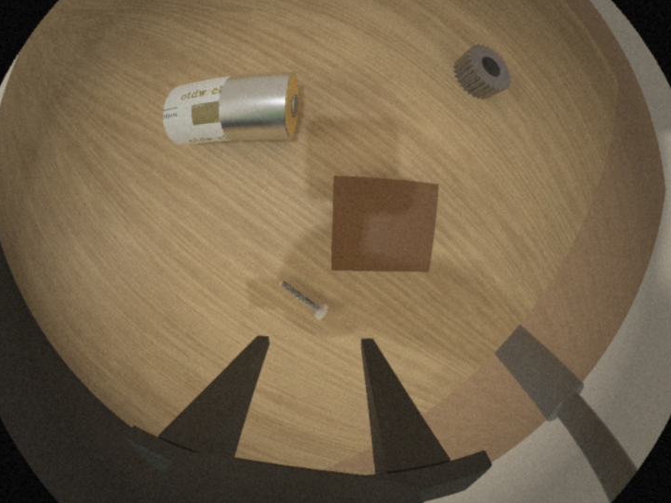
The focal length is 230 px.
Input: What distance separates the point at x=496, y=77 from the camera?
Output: The range from the camera to the point at x=496, y=77 is 3.2 in.
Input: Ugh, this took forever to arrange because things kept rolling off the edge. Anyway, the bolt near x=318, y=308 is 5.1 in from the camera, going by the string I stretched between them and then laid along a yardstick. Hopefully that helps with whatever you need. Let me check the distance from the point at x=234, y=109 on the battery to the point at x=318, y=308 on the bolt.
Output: Measured point to point, the point at x=234, y=109 on the battery and the point at x=318, y=308 on the bolt are 4.3 in apart.
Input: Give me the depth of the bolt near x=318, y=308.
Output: The z-distance from the camera to the bolt near x=318, y=308 is 5.1 in.
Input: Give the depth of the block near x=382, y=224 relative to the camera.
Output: The depth at the block near x=382, y=224 is 3.4 in.
